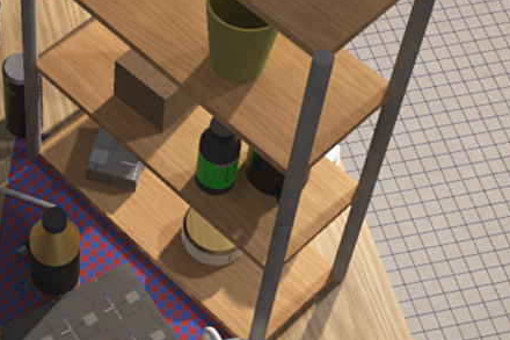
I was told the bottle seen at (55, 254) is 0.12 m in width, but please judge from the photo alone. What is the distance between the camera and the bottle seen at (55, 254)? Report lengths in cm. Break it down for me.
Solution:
Physical size ≈ 5.8 cm
Edges: (30, 254), (79, 254)
Apparent size = 79 - 30 = 49 px
Focal length ≈ 1350 px
Depth = focal length × physical size / apparent size = 1350 × 5.8 / 49 = 159.8 cm
